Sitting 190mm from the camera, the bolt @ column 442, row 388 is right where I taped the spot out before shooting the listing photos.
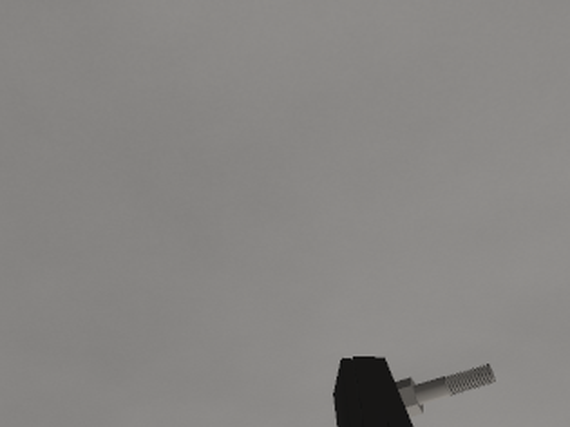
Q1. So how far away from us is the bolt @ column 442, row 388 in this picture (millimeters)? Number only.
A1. 190

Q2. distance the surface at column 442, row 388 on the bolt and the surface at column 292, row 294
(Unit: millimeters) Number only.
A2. 38

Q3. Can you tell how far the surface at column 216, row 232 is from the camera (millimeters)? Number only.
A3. 160

